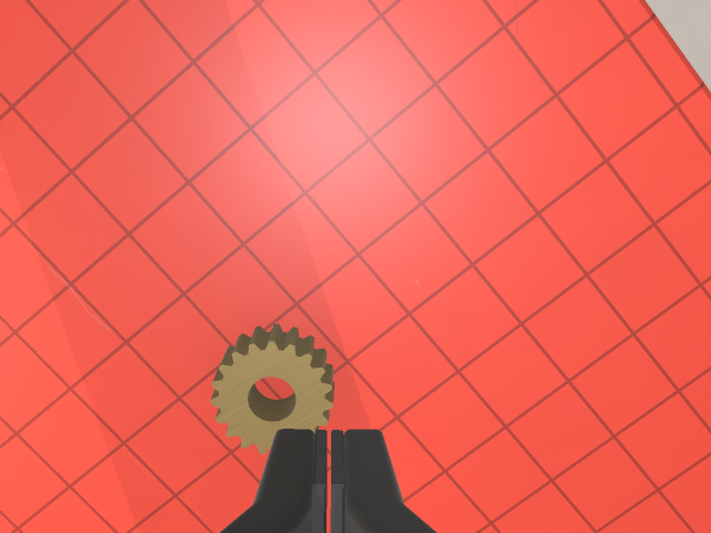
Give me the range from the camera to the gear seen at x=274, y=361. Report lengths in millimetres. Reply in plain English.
247 mm, roughly.
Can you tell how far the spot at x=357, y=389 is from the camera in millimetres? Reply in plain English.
Its depth is about 267 mm.
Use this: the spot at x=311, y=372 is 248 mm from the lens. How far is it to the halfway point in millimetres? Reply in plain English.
That comes to 124 mm.
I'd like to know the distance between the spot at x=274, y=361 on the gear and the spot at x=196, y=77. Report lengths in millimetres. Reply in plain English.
87 mm
